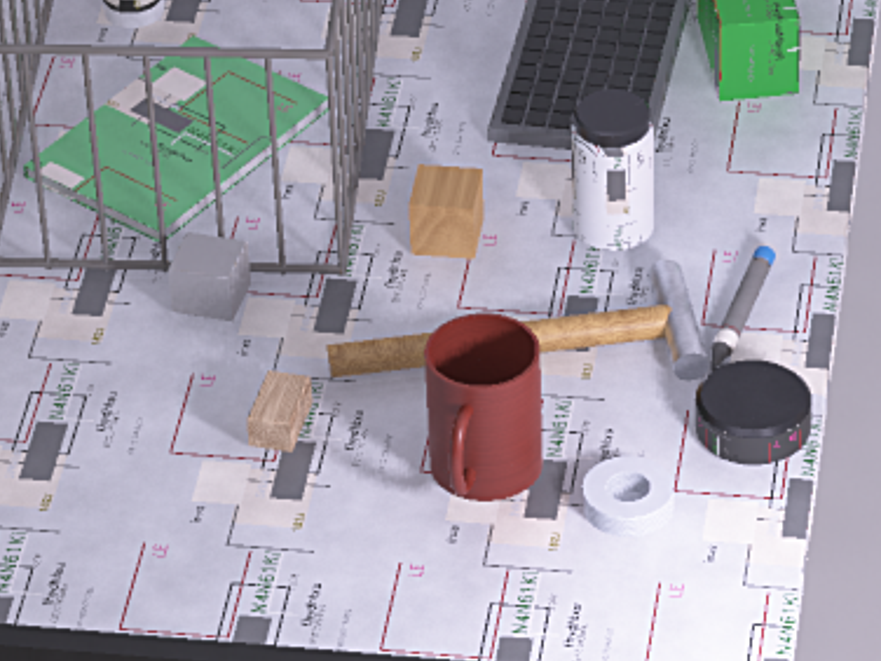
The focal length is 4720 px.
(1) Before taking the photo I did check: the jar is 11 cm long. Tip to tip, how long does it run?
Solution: 11 cm
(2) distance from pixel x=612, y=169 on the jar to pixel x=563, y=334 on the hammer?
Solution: 12 cm
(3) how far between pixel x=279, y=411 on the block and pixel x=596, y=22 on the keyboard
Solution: 47 cm
